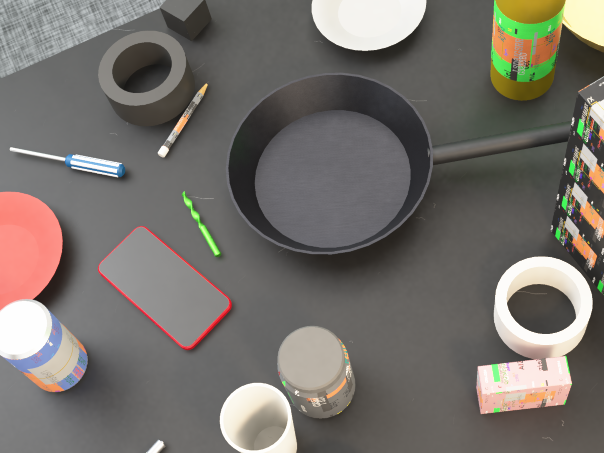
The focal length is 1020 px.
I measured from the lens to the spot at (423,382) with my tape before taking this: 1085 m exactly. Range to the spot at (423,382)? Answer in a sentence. About 1085mm, going by the photo. Is 1085 m a typo?
